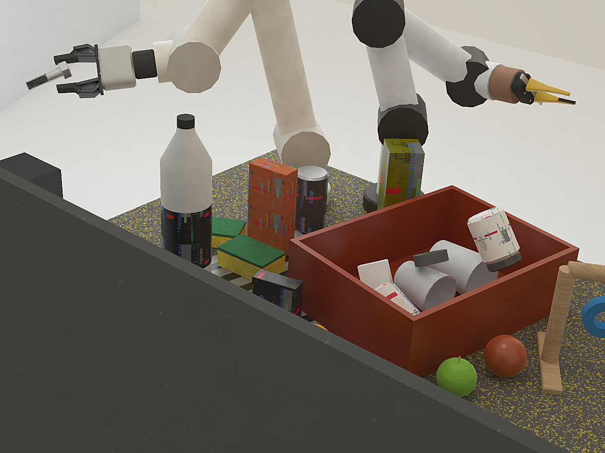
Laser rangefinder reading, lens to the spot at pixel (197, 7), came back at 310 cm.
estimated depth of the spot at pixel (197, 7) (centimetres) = 310
